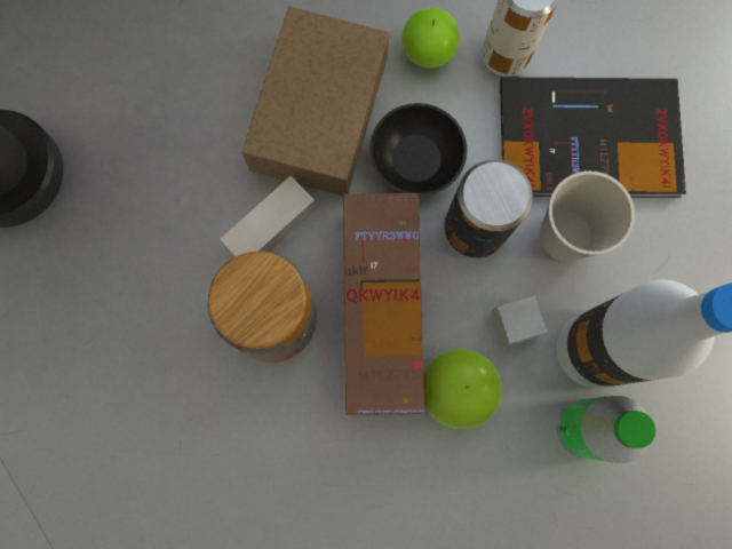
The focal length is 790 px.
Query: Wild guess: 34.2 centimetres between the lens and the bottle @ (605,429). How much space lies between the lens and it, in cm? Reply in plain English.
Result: Looks like 65.7 centimetres.
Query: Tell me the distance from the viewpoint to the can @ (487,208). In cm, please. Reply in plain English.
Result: I'd estimate 69.1 centimetres.
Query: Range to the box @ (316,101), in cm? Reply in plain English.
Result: Roughly 77.5 centimetres from the viewpoint.
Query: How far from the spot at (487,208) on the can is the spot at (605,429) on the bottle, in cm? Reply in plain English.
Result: Somewhere around 21.2 centimetres.
